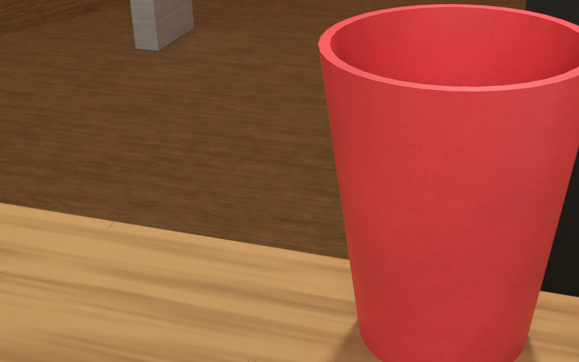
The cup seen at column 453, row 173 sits 21 centimetres from the camera.
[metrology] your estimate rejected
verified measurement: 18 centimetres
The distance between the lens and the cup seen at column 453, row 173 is 18 centimetres.
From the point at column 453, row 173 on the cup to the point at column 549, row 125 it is 2 centimetres.
